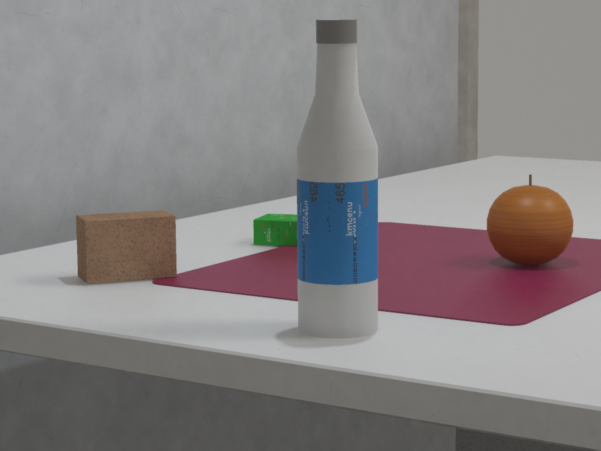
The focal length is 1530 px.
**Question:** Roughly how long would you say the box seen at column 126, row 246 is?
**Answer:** 8.7 centimetres

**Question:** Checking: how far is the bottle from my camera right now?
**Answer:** 110.8 centimetres

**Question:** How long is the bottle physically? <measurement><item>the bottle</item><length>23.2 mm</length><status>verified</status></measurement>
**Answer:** I think there's been a mix-up: it looks like 23.2 centimetres, not 23.2 mm.

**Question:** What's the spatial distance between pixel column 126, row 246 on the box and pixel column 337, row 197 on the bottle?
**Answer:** 29.9 centimetres

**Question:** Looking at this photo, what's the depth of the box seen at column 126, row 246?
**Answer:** 134.3 centimetres

